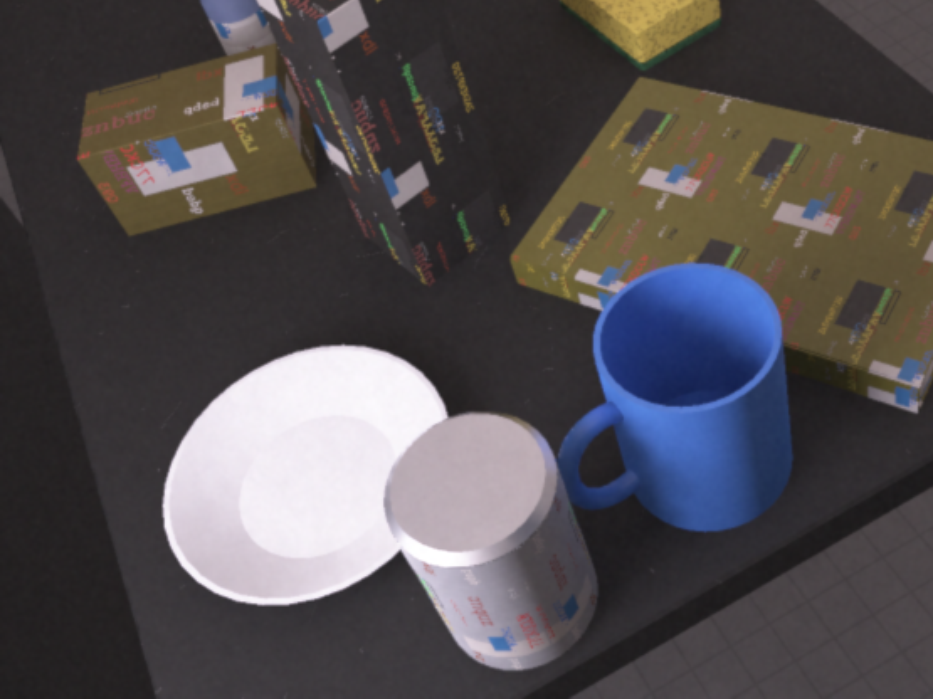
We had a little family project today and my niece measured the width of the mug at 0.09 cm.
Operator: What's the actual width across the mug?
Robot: 0.09 cm can't be right. It looks like about 0.09 m.
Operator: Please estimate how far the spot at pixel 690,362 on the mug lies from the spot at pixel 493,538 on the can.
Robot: ~0.176 m
